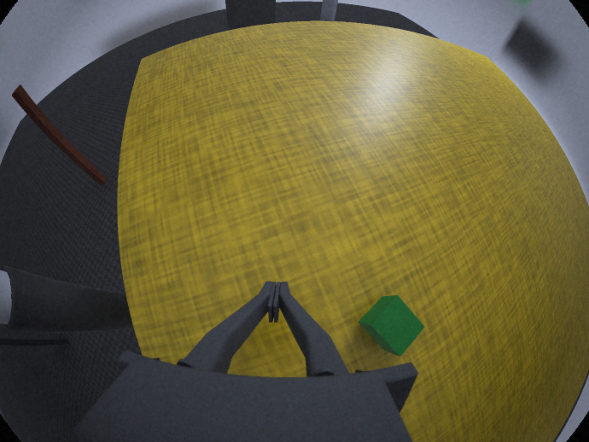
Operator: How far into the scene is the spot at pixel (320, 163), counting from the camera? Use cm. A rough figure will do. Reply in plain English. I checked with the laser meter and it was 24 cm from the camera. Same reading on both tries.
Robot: The spot at pixel (320, 163) has a depth from the camera of 24 cm.
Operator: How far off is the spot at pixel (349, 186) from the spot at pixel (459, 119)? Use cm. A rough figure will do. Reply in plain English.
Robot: As the crow flies, the spot at pixel (459, 119) to the spot at pixel (349, 186) is 31 cm.
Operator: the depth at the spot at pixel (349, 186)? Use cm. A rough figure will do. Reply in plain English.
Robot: Along the camera's viewing axis, the spot at pixel (349, 186) is 23 cm out.
